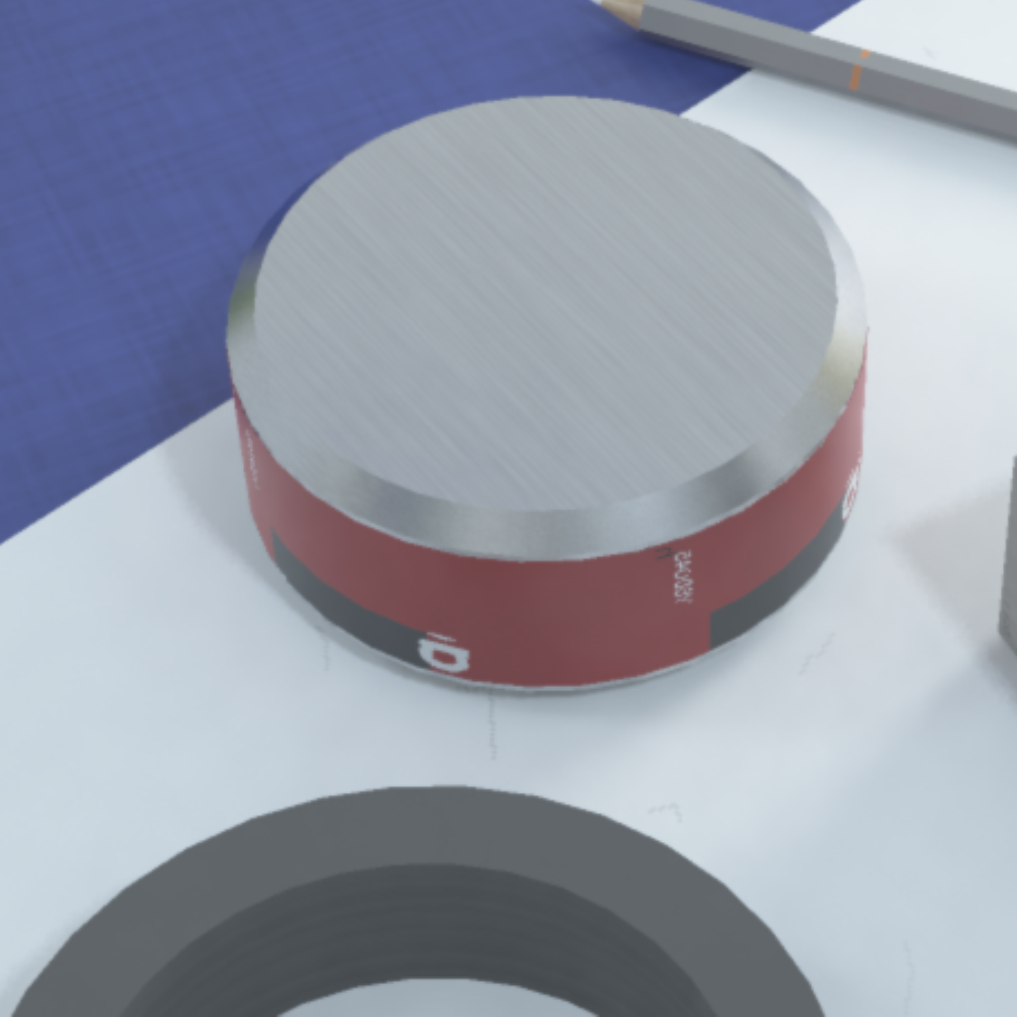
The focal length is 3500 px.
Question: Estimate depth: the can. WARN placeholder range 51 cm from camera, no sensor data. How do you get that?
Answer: True size ≈ 8.2 cm
Edges: (233, 393), (863, 393)
Size in the image = 863 - 233 = 630 px
Depth = focal length × true size / size in the image = 3500 × 8.2 / 630 = 45.6 cm
